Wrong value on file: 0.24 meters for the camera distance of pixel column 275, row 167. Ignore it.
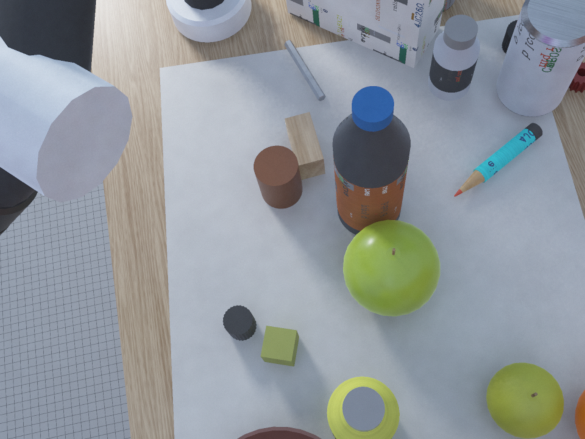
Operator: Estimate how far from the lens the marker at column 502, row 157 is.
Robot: 0.64 meters
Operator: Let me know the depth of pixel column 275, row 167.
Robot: 0.61 meters
